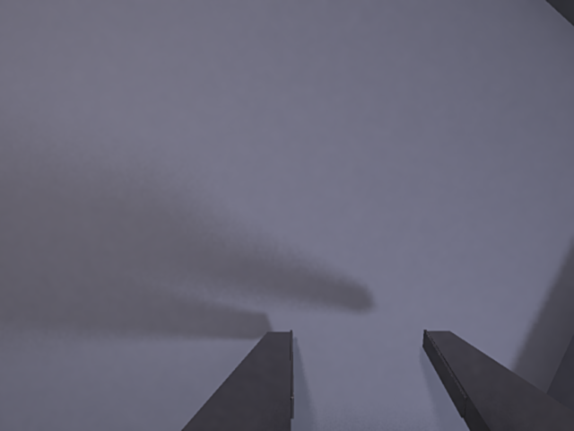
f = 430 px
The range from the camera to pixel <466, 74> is 5.8 inches.
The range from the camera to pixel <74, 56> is 4.6 inches.
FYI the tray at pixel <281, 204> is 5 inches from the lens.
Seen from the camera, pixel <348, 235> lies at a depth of 5.2 inches.
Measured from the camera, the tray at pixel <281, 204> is 5 inches away.
